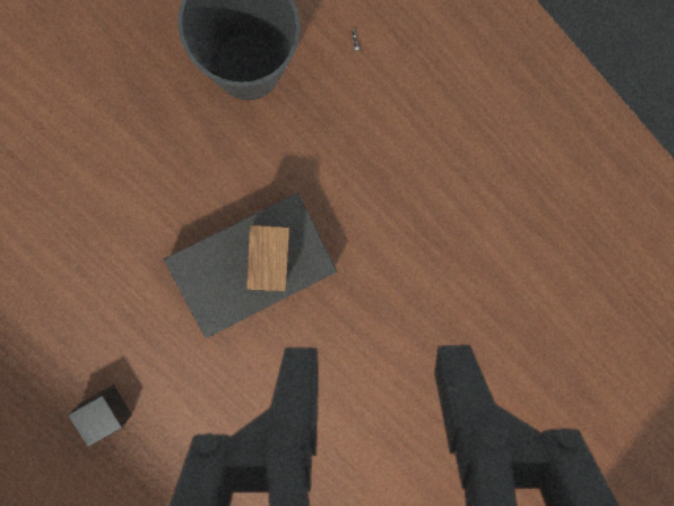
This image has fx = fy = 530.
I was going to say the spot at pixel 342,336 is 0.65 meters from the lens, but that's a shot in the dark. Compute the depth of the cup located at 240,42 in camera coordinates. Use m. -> 0.467 meters.
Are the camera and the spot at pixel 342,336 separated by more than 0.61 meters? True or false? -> False.
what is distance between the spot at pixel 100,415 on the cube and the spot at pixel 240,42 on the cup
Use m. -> 0.343 meters.
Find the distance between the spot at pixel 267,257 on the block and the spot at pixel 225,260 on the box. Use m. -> 0.052 meters.
